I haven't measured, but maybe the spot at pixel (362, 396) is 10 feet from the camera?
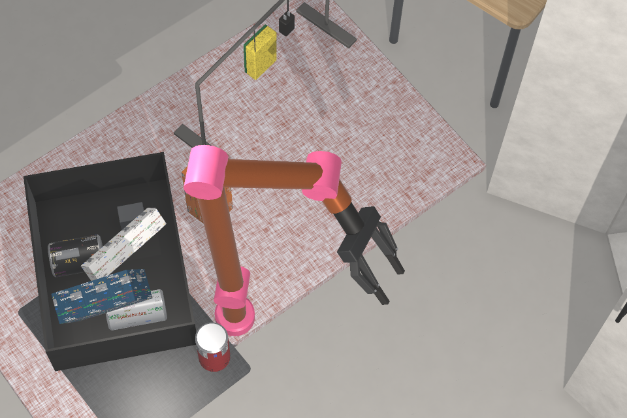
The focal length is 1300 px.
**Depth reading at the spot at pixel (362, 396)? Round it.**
12 feet

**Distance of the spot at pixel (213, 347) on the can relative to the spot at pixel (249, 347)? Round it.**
3 feet

